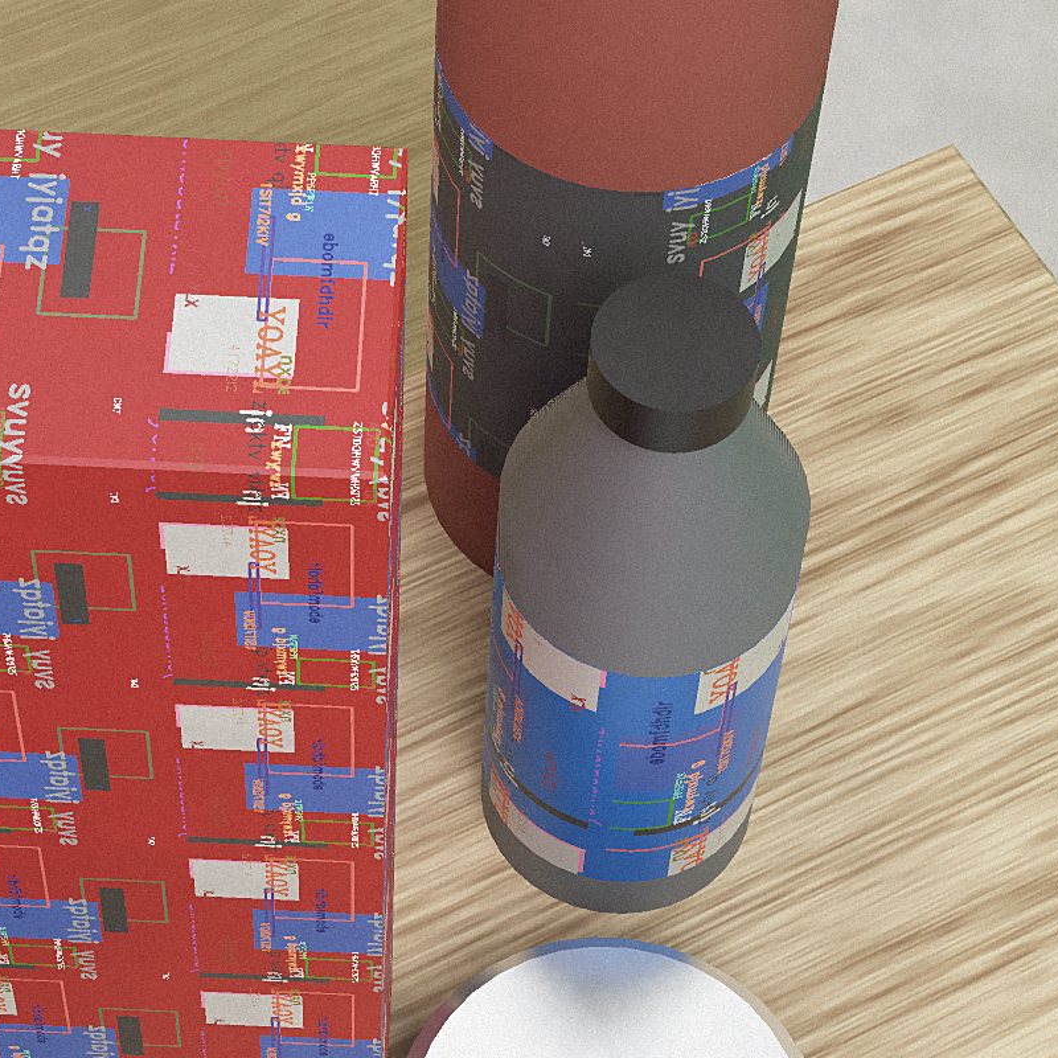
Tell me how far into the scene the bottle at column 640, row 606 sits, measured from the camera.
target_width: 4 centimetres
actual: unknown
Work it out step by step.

Actual size ≈ 5.7 cm
Edges: (494, 581), (792, 604)
Size in pixels = sqrt((792 - 494)^2 + (604 - 581)^2) = 299 px
Focal length ≈ 3510 px
Depth = focal length * actual size / size in pixels = 3510 * 5.7 / 299 = 66.9 cm
